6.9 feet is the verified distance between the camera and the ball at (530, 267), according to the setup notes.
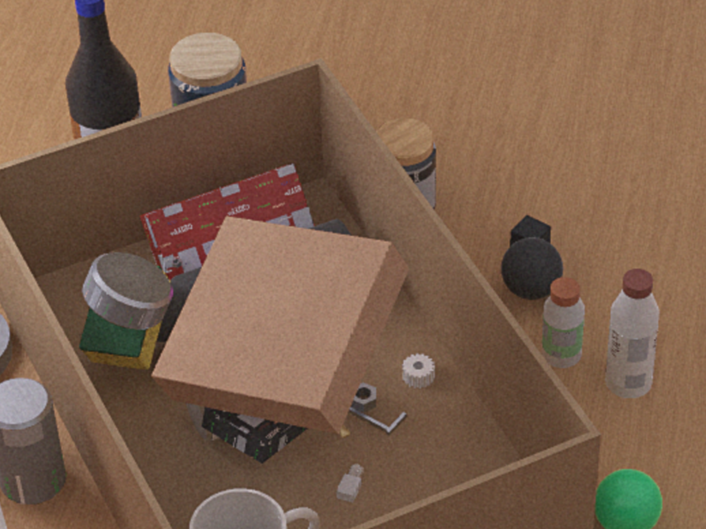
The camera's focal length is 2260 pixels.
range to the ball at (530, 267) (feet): 6.9
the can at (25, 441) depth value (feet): 6.3
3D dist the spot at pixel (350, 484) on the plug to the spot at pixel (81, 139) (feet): 1.4
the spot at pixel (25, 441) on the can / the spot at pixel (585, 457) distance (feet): 1.6
